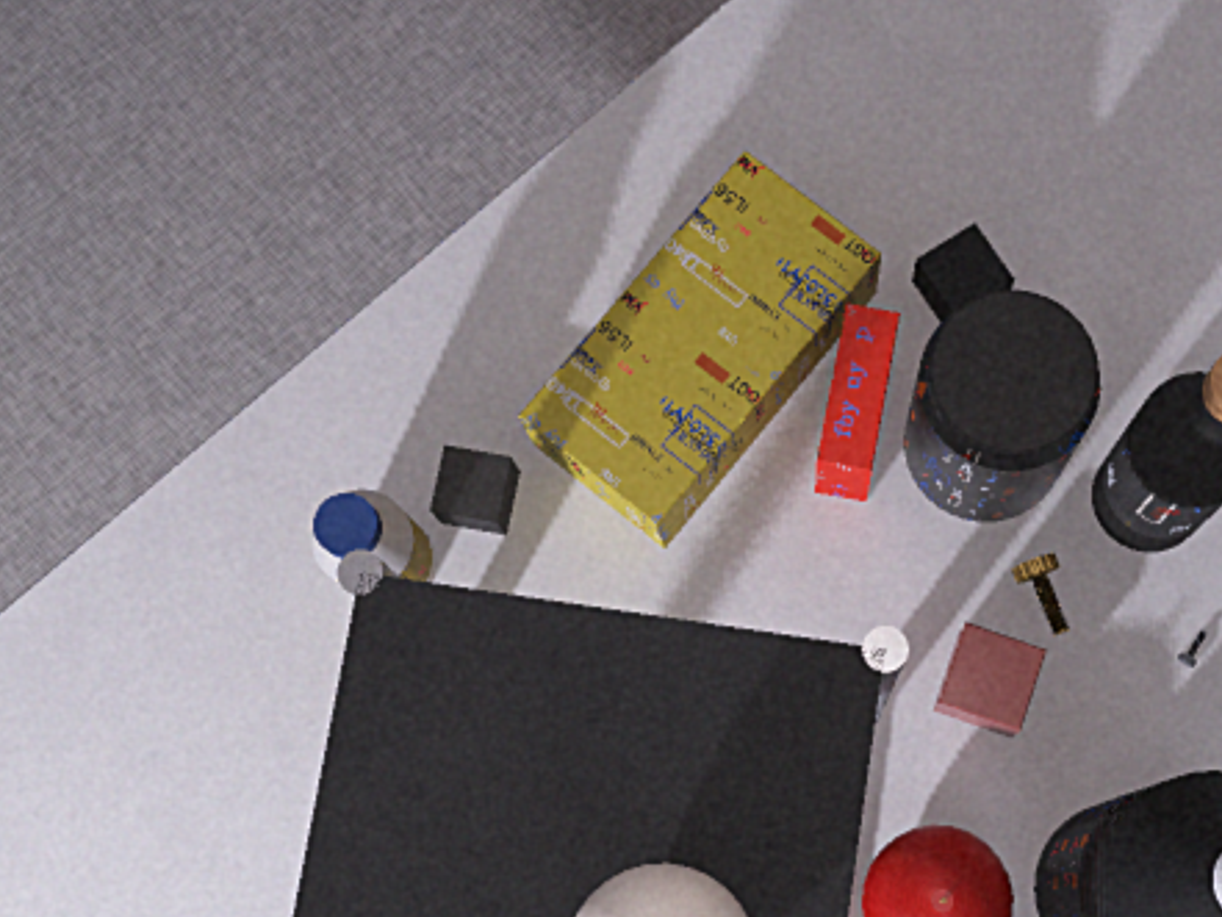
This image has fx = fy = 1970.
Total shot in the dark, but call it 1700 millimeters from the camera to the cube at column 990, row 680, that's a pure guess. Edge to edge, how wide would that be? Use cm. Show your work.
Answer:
Depth ~ 97.6 cm
Endpoints: (948, 666), (1032, 694)
Span in the image = sqrt((1032 - 948)**2 + (694 - 666)**2) = 89 px
Actual span = depth * span in the image / focal length = 97.6 * 89 / 1970 = 4.4 cm
